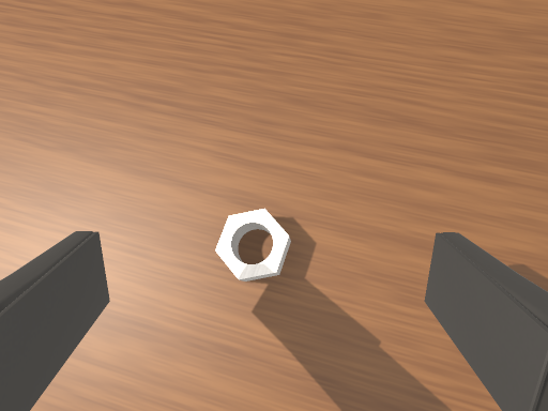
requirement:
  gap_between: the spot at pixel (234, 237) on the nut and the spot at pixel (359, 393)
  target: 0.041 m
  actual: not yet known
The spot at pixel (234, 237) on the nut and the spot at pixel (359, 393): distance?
Approximately 0.076 m

